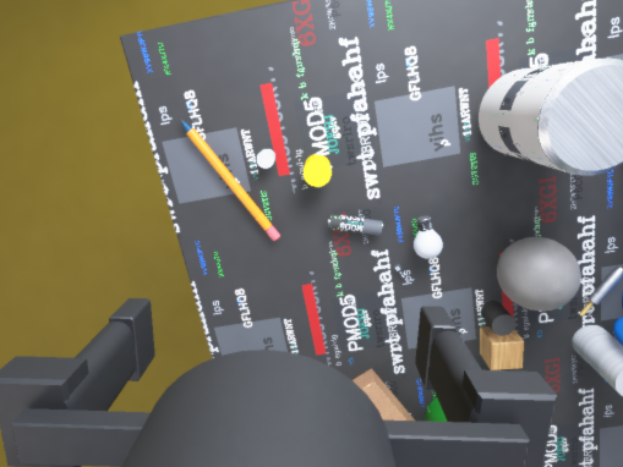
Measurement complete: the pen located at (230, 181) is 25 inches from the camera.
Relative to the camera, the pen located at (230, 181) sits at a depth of 25 inches.
